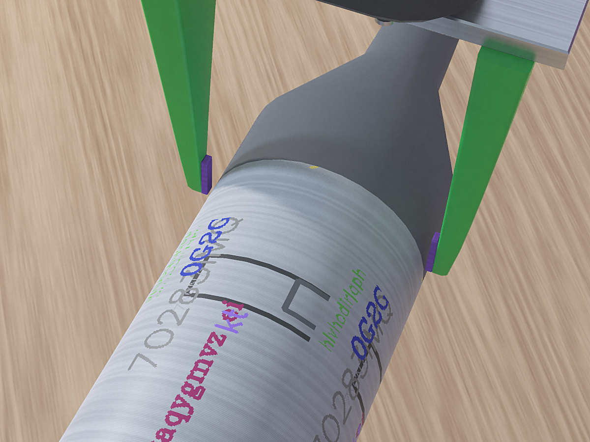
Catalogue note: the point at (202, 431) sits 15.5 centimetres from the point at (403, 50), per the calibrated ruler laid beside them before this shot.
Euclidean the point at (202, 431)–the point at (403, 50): 15.5 centimetres
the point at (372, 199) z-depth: 28.9 centimetres
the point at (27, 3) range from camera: 53.2 centimetres
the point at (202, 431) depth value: 24 centimetres
